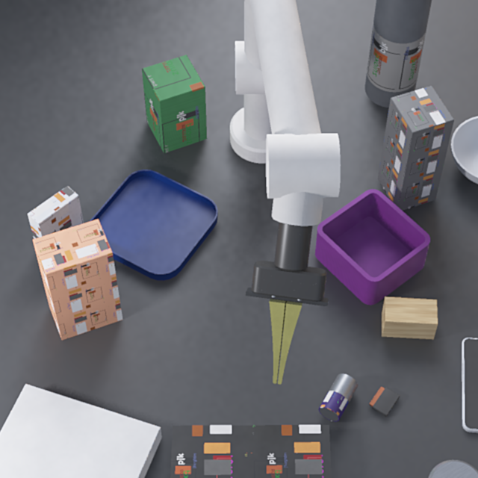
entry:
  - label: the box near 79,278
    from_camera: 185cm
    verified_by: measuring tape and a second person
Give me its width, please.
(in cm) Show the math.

Depth = 185.0 cm (given)
Opposite edges: (46, 290), (114, 268)
Span in the image = √((114 − 46)² + (290 − 268)²) = 71 px
Focal length ≈ 1150 px
Physical span = depth × span in the image / focal length = 185.0 × 71 / 1150 = 11.4 cm
